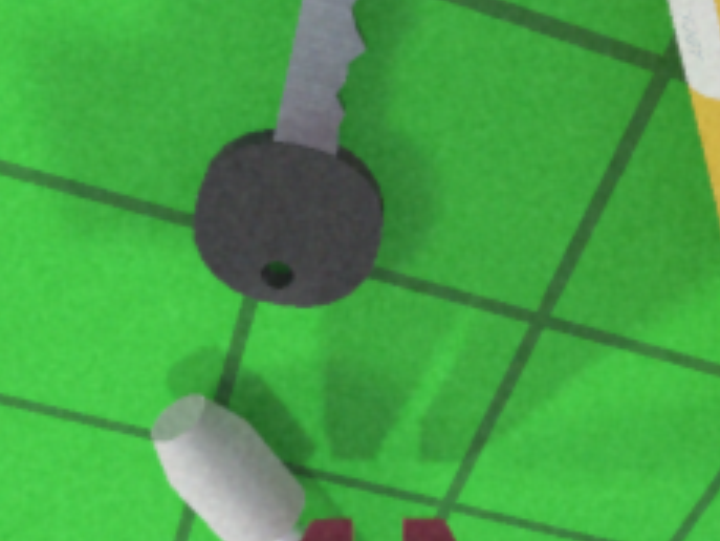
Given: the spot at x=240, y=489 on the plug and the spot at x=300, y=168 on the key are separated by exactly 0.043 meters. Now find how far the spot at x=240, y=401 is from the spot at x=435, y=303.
0.03 meters
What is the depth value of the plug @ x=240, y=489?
0.136 meters
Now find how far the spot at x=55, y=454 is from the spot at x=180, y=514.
0.02 meters
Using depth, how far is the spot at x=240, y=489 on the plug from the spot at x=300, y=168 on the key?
0.043 meters
